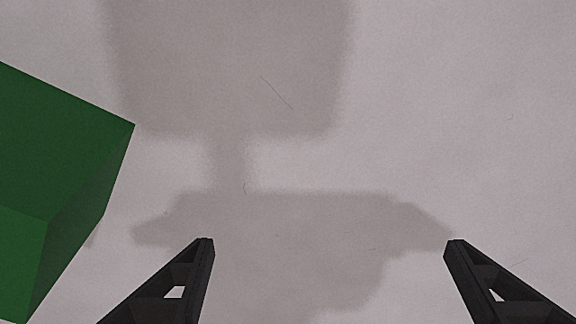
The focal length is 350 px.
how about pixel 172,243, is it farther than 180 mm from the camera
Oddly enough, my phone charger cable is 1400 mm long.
No.
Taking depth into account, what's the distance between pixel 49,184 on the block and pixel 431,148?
About 112 mm.
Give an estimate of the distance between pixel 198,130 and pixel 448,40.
81 mm
